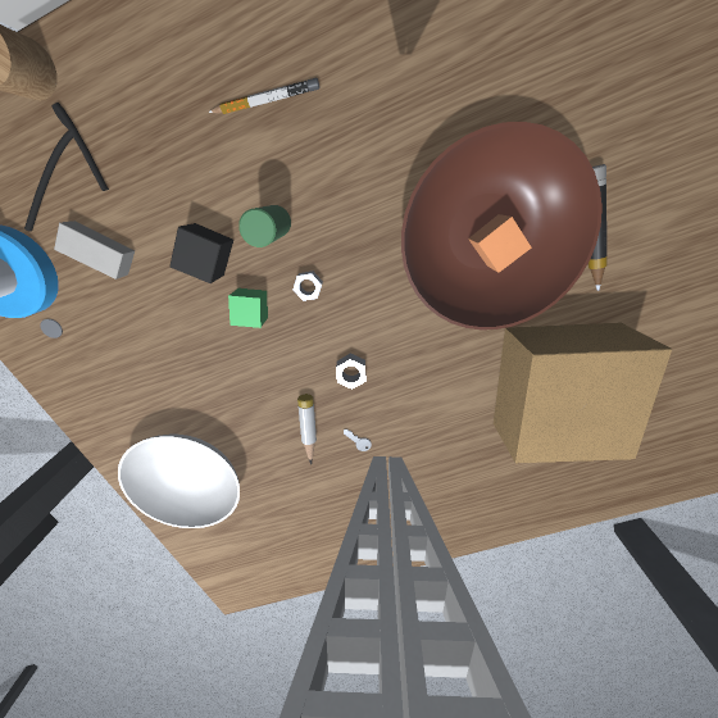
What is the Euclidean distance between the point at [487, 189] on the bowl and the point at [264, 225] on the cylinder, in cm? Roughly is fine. roughly 20 centimetres
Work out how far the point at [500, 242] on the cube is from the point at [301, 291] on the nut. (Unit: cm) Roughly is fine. They're about 19 centimetres apart.
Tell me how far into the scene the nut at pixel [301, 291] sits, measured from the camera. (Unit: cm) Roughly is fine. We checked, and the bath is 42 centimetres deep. 37 centimetres from the camera.
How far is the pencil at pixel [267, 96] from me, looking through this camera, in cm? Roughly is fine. It's roughly 31 centimetres from the lens.
